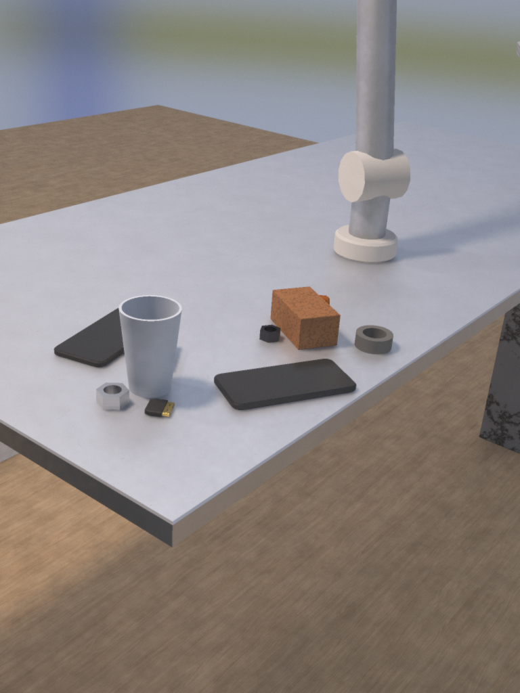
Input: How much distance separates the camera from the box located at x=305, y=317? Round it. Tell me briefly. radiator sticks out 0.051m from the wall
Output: About 1.09m.
